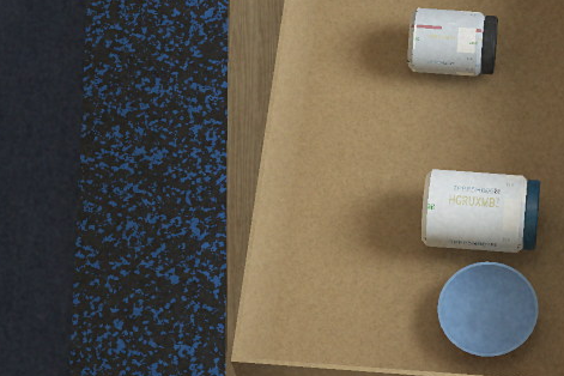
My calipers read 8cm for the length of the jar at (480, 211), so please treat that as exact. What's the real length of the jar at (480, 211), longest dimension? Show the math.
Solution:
Real size ≈ 8.0 cm (from the question)
Answer: 8.0 cm
